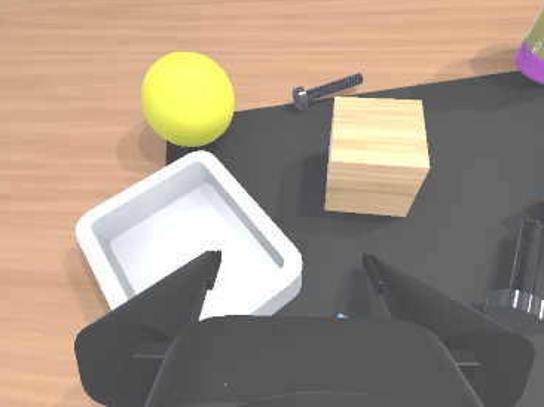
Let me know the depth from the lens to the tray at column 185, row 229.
19.8 cm.
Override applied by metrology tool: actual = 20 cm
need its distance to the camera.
20 cm, as you mentioned.
